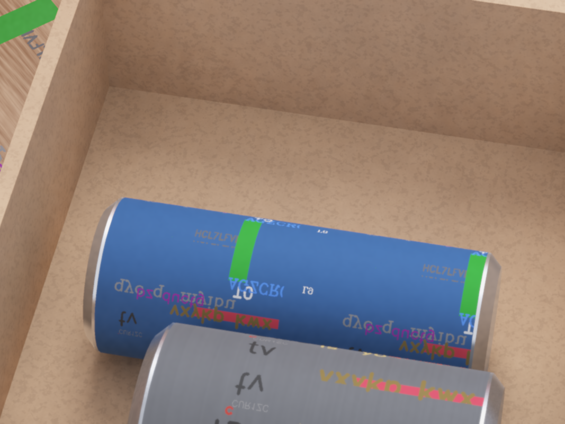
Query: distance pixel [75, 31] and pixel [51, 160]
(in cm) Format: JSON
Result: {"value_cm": 4.7}
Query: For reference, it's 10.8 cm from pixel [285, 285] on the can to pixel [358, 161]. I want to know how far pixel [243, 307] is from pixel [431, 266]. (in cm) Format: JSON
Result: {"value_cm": 6}
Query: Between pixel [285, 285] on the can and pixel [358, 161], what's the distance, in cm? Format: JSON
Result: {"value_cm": 10.8}
